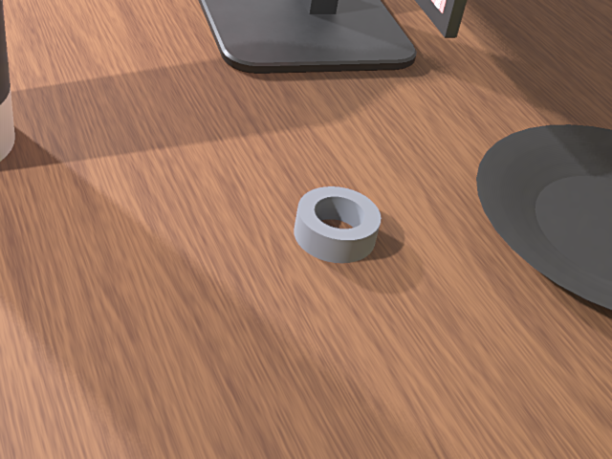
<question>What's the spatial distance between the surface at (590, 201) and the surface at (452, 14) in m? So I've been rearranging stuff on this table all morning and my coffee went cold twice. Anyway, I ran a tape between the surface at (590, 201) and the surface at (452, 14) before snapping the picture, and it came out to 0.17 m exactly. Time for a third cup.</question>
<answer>0.17 m</answer>
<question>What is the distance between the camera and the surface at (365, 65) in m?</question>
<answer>about 0.623 m</answer>
